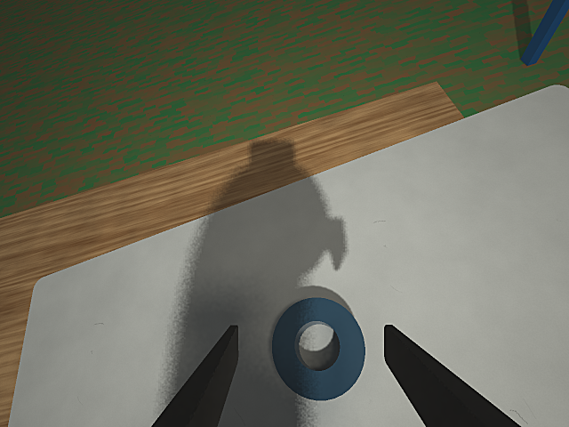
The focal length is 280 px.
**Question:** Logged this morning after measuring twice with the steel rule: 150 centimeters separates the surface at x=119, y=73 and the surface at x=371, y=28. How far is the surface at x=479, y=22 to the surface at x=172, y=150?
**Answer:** 151.2 centimeters

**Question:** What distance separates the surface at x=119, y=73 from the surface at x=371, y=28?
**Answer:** 150 centimeters

